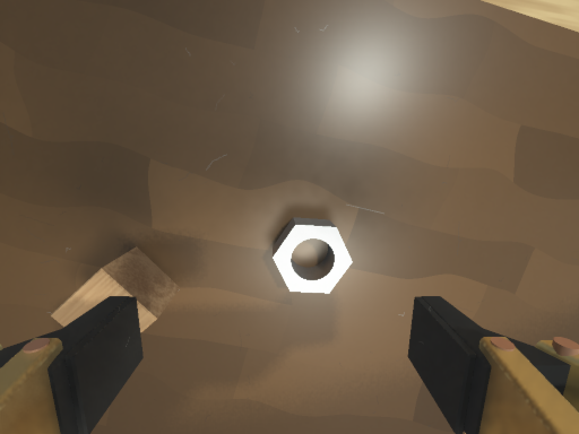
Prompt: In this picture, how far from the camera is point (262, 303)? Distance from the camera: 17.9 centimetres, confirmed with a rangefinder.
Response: 17.9 centimetres

